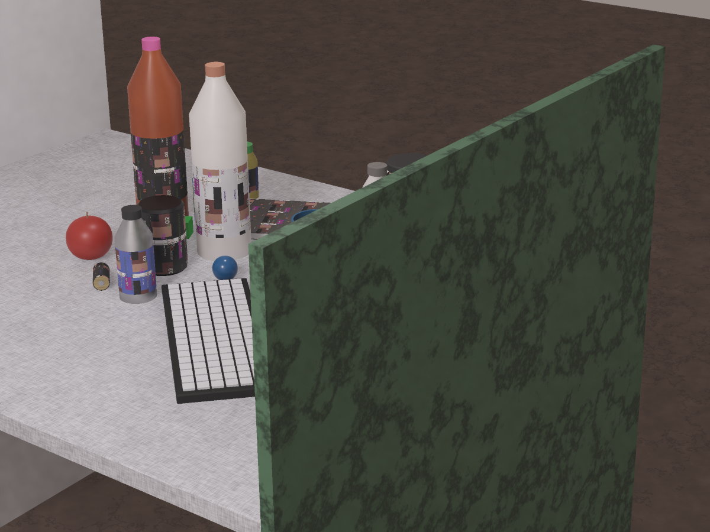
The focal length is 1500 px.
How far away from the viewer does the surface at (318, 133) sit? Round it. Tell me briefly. It's 5.3m away.
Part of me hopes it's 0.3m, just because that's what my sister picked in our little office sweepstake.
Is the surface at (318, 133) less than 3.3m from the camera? No
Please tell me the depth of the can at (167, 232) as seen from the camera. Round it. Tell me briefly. About 2.3m from the camera.
